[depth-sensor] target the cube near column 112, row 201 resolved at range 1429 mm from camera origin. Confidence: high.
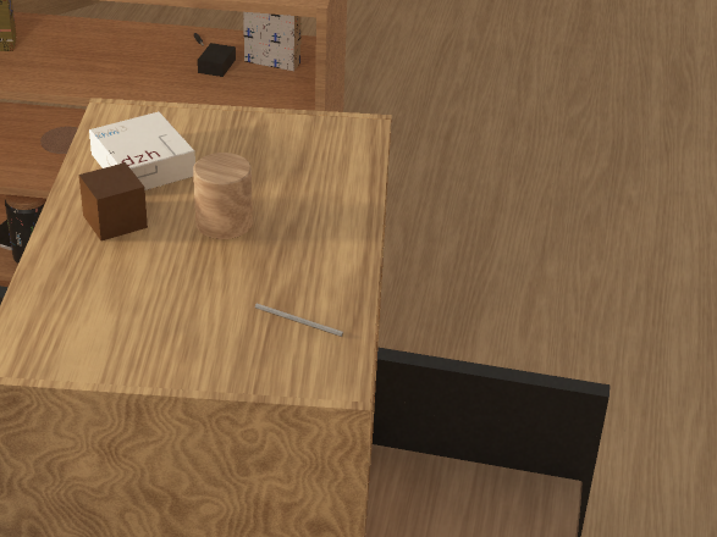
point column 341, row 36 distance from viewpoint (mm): 3225
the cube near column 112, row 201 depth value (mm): 1429
